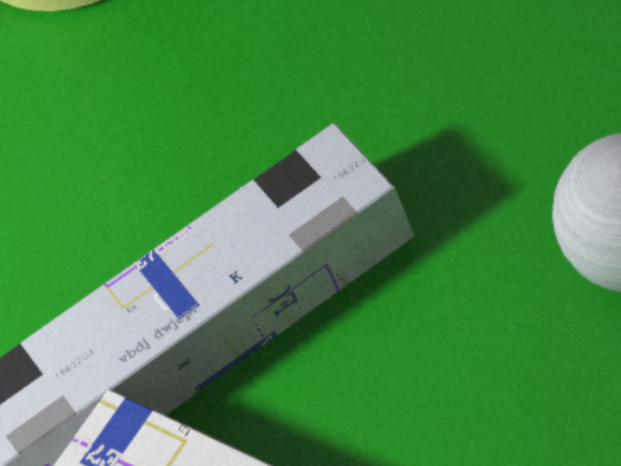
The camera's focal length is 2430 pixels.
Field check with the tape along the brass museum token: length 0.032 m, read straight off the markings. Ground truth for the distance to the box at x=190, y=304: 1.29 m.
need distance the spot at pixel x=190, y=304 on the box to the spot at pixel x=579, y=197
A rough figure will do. 0.22 m.
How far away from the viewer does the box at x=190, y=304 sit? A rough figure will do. 1.29 m.
